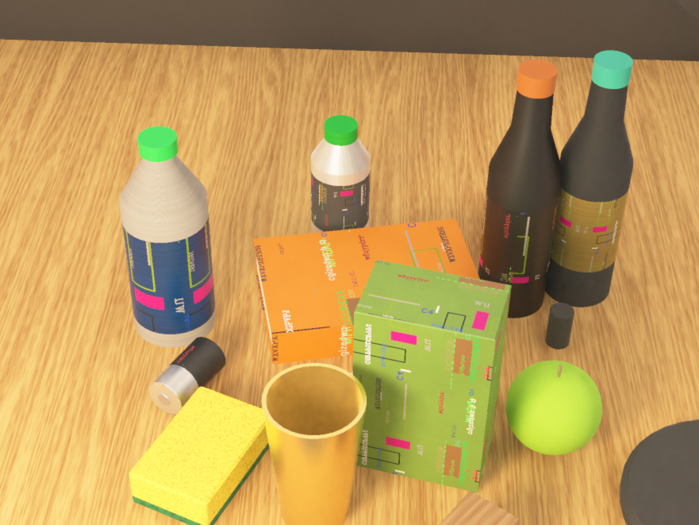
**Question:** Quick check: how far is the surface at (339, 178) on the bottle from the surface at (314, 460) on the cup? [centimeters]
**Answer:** roughly 34.1 cm

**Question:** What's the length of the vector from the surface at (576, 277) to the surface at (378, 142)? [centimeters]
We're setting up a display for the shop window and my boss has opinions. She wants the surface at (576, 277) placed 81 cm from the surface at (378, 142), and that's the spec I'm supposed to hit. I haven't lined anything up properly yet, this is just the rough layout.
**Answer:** roughly 30.4 cm

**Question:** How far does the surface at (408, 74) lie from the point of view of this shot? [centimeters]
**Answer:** roughly 140.2 cm

